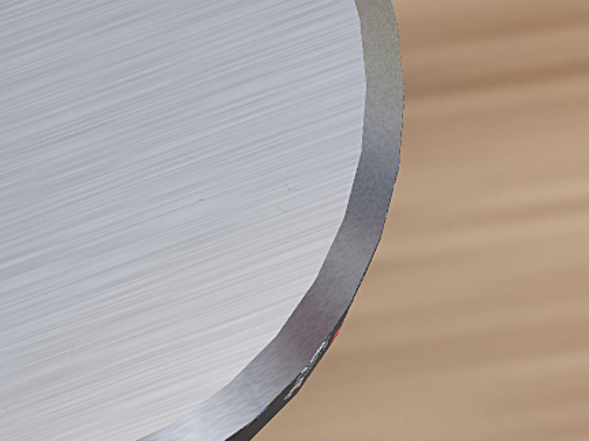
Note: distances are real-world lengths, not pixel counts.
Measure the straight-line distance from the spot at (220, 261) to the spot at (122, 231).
1 cm

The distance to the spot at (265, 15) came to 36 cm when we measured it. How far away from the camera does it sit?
36 cm

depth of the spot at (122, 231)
35.6 cm

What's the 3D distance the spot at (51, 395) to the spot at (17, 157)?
2.4 cm

